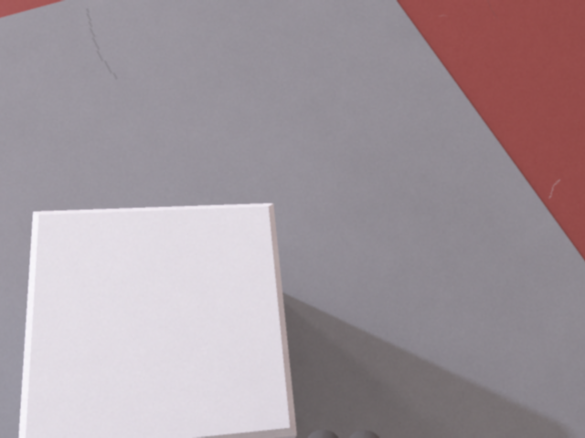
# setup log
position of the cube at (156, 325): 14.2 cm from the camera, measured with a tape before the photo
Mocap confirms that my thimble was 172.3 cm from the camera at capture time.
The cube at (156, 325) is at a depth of 14.2 cm.
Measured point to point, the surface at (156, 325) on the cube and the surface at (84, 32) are 13.4 cm apart.
